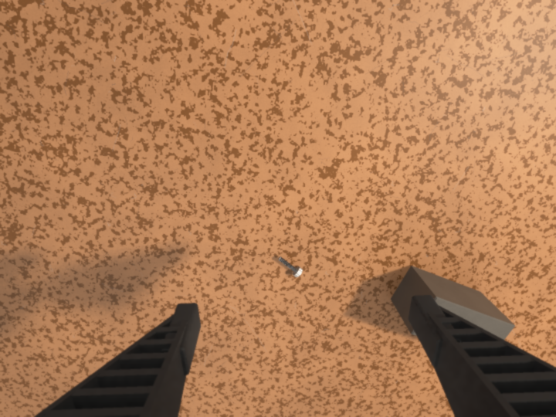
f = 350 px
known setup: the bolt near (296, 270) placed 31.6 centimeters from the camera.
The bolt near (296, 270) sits 31.6 centimeters from the camera.
